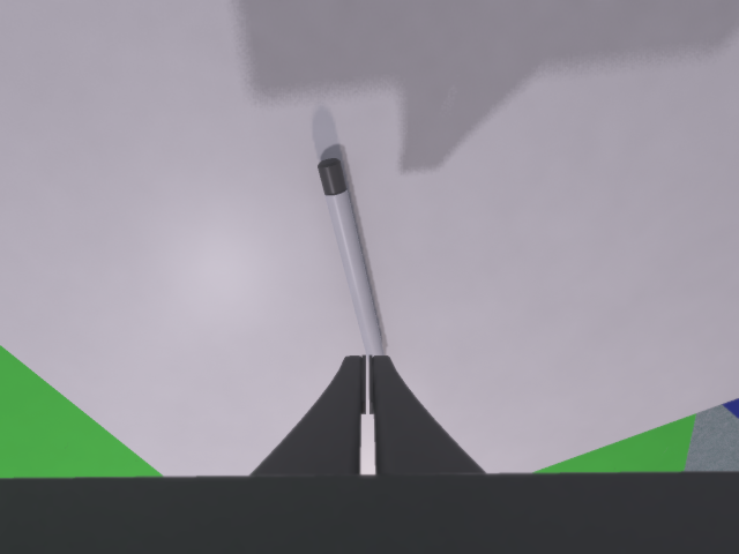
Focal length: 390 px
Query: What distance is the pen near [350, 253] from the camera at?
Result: 0.181 metres
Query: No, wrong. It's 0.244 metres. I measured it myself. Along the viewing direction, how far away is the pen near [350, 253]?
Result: 0.244 metres
